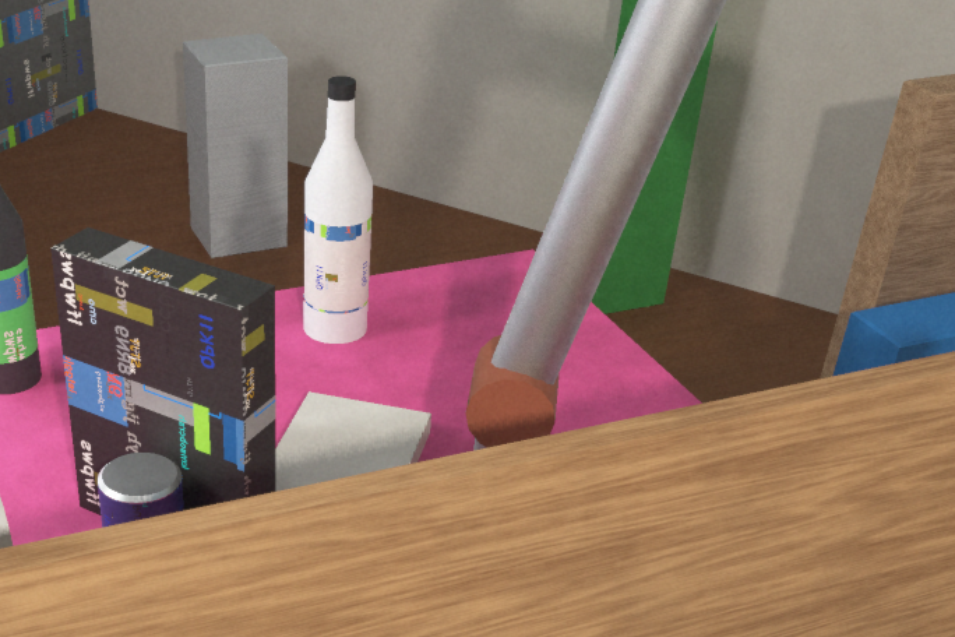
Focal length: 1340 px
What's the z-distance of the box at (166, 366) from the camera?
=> About 1156 mm
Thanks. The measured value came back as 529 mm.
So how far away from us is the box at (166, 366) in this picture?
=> 529 mm
